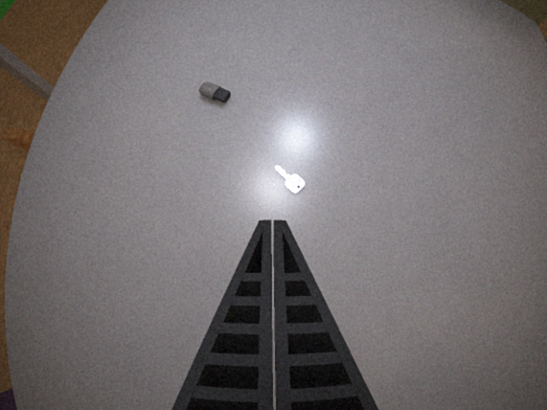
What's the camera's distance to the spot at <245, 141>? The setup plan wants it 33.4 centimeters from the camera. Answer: About 31.7 centimeters
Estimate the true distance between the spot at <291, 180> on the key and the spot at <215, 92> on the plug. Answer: About 15.2 centimeters
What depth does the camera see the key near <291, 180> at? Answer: About 30.2 centimeters
